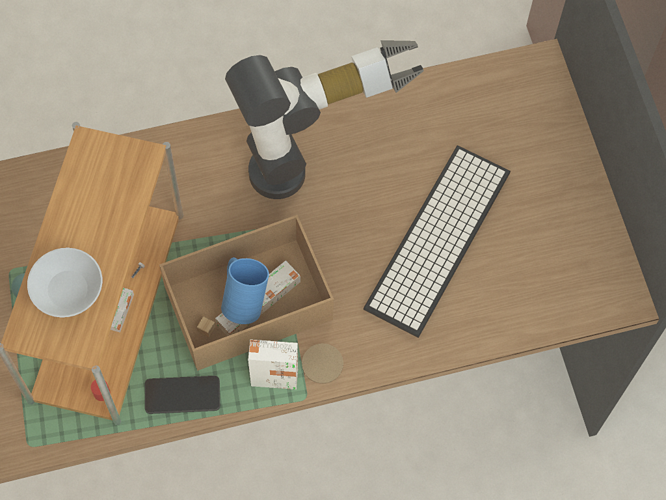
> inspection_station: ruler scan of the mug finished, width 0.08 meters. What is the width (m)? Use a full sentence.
Width-wise, the mug comes in at 0.08 meters.
